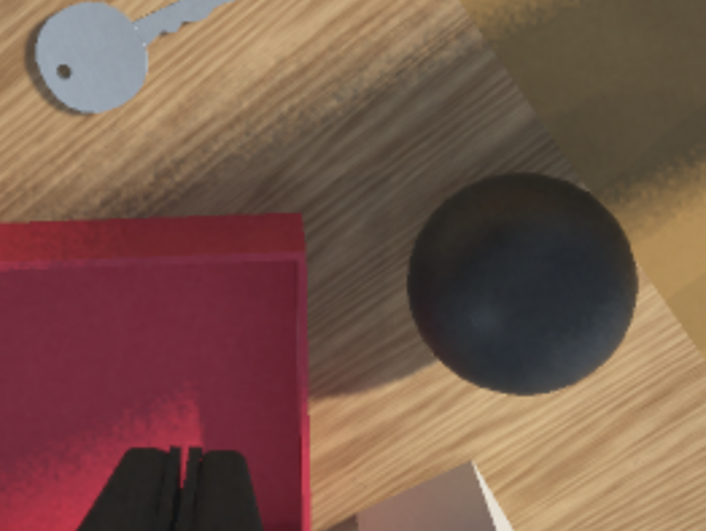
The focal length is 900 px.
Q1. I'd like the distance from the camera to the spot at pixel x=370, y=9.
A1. roughly 23 cm

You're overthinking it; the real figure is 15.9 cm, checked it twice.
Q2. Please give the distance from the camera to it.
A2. 15.9 cm

